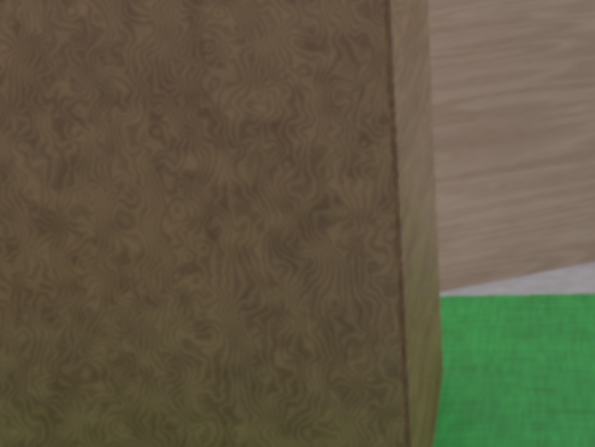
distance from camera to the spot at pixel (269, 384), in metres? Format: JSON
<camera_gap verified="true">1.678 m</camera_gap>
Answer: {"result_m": 1.678}
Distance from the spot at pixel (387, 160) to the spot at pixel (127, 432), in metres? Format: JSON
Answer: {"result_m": 0.354}
